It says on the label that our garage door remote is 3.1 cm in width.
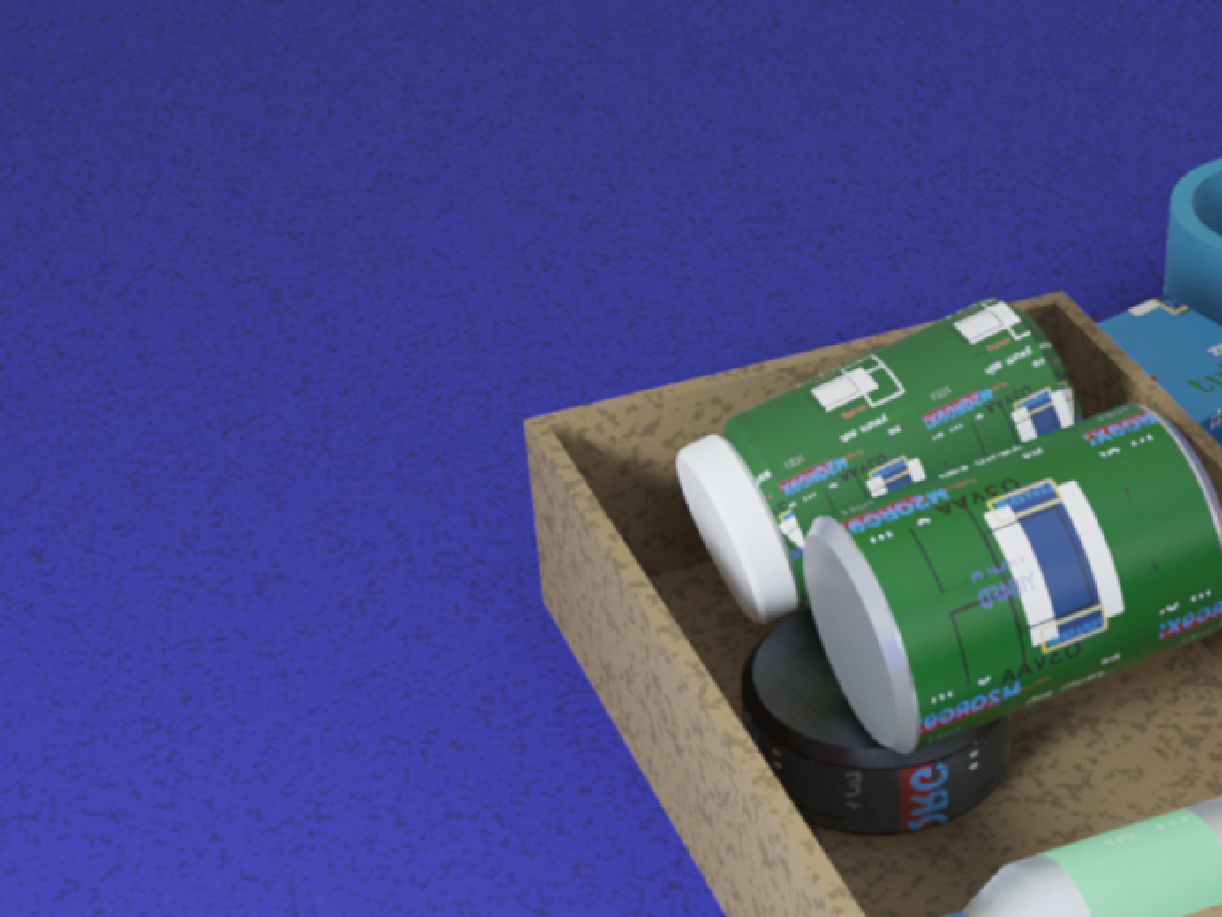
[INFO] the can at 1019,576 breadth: 7.2 cm
